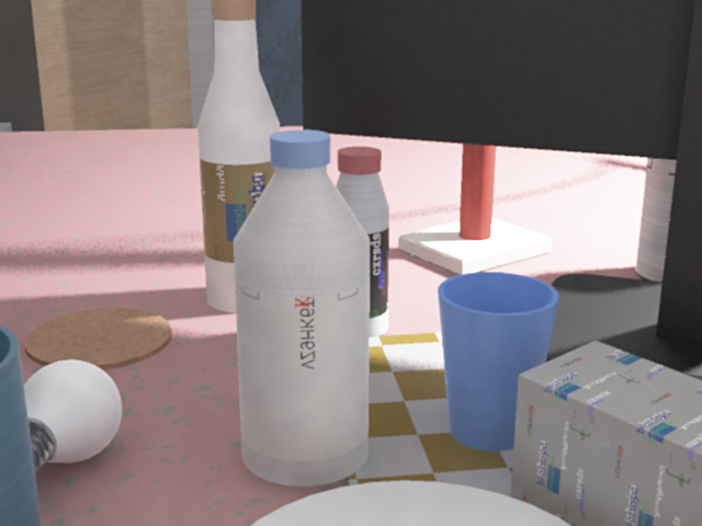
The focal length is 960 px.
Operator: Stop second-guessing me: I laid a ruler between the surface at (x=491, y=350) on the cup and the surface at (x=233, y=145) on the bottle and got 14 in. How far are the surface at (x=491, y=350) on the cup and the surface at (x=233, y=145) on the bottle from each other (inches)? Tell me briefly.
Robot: 14 in
